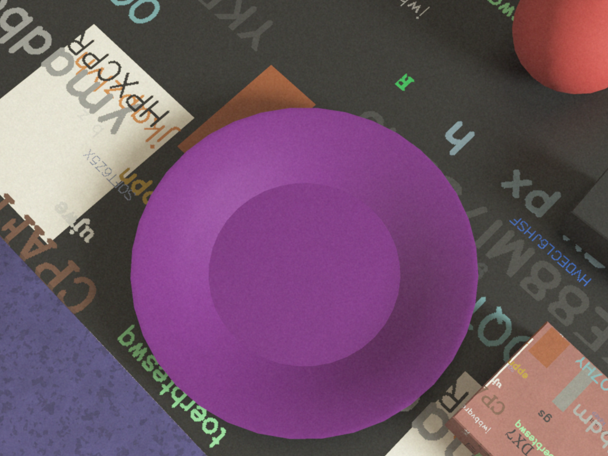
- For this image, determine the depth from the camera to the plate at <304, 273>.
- 53.1 cm
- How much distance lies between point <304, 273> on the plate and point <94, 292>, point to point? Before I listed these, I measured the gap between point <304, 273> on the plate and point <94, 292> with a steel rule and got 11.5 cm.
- 11.5 cm
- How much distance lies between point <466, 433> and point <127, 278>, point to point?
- 19.8 cm
